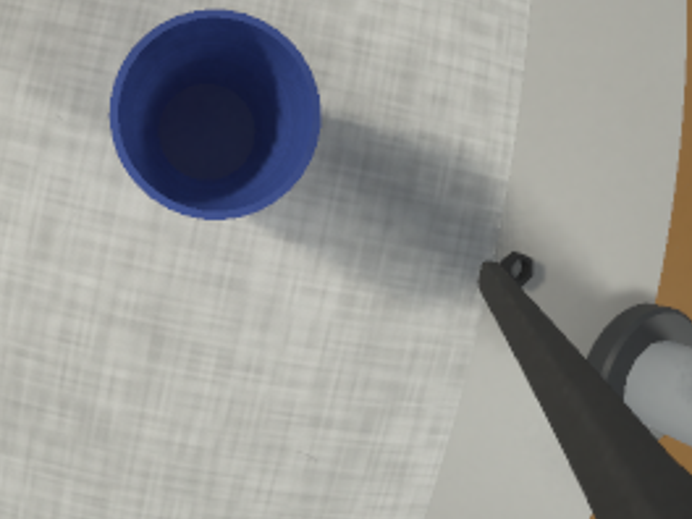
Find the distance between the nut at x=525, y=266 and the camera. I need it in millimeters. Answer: It's roughly 324 millimetres from the lens.
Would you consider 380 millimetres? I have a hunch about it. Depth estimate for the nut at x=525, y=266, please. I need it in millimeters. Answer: Roughly 324 millimetres from the viewpoint.
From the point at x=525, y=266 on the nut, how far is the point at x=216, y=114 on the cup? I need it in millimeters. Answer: It's about 180 millimetres.
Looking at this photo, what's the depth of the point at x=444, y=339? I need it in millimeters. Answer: Depth: 321 millimetres.
